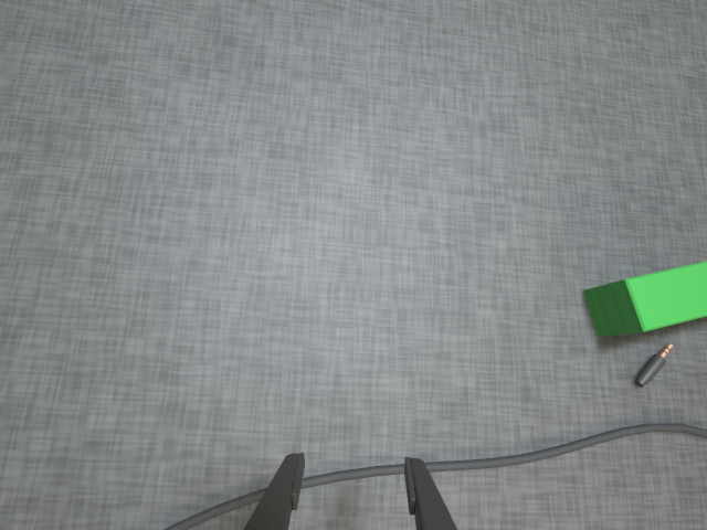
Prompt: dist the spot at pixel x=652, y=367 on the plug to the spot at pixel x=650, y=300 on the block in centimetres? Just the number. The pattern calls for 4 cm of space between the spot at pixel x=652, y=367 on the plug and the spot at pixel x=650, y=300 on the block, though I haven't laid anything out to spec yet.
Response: 5.7

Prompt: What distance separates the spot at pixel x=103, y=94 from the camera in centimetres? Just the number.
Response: 28.3

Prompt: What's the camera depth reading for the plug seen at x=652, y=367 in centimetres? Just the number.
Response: 28.3

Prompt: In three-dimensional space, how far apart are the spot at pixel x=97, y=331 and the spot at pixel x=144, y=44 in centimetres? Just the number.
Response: 19.8

